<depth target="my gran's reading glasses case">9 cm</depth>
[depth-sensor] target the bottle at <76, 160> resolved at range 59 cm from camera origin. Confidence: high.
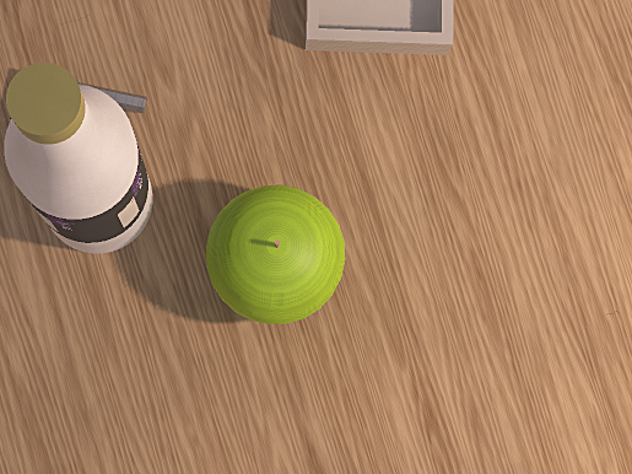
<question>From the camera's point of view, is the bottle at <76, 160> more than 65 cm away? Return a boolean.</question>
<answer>false</answer>
